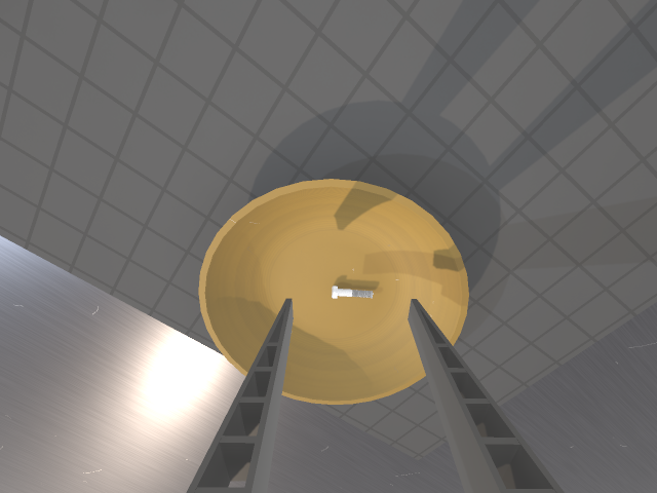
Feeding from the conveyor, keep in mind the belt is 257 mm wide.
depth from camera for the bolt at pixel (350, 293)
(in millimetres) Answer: 149
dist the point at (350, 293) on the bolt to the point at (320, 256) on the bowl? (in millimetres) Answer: 25
